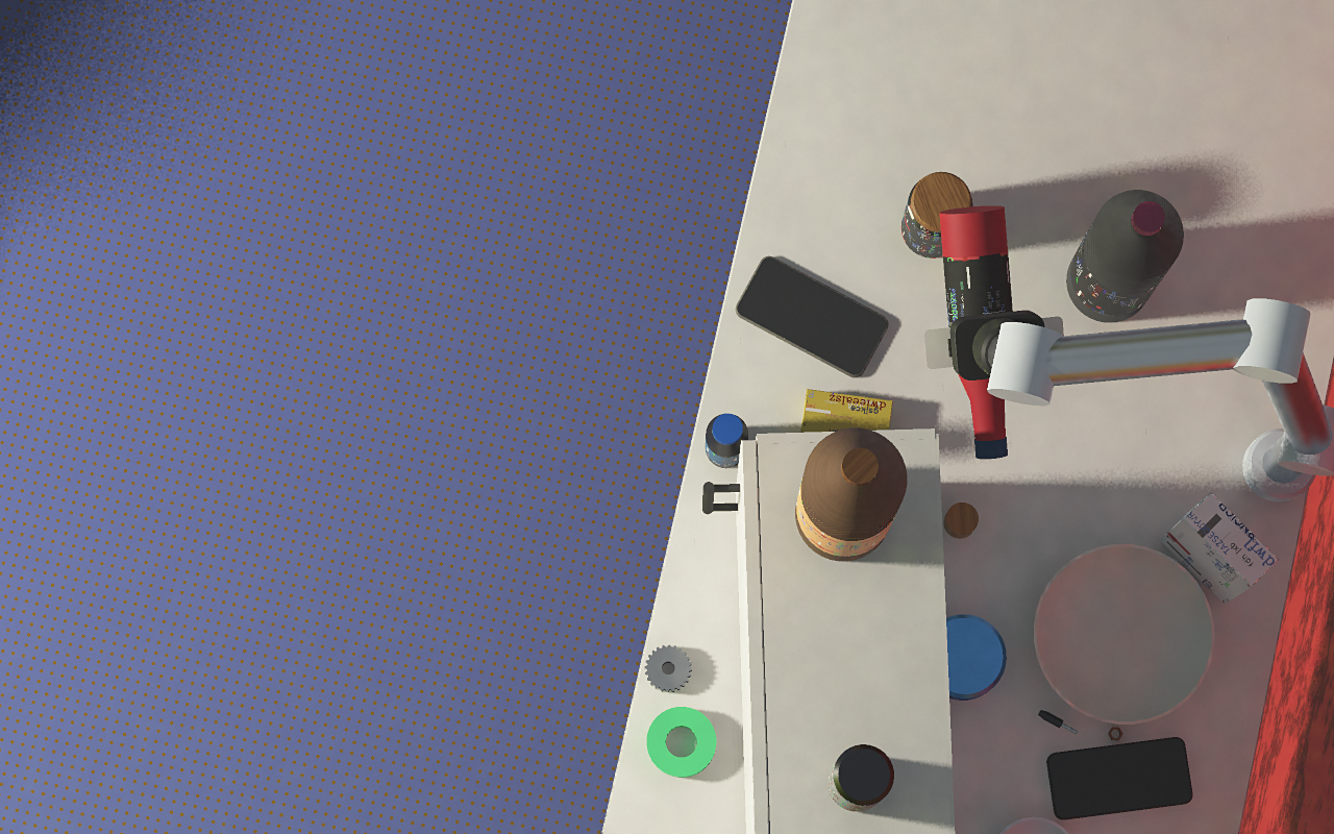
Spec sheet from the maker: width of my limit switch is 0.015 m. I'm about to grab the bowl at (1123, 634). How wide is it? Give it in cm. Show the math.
Depth: about 344.0 cm
Opposite edges: (1034, 634), (1213, 634)
Apparent size = 1213 - 1034 = 179 px
Focal length: about 3410 px
Actual size = depth * apparent size / focal length = 344.0 * 179 / 3410 = 18.1 cm
